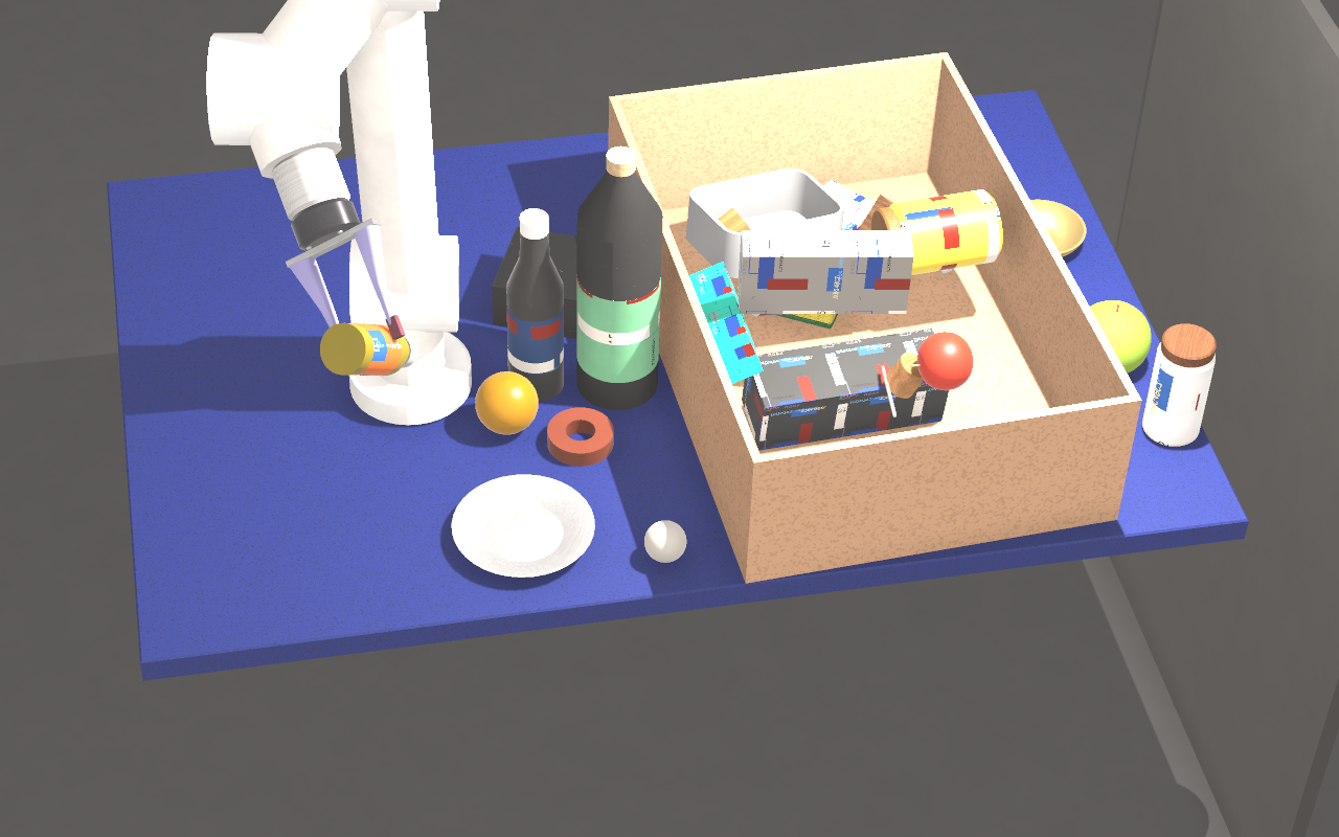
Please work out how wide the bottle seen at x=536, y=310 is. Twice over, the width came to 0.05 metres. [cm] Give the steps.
Actual size = 5.0 cm (from the question)
So the width is 5.0 cm.
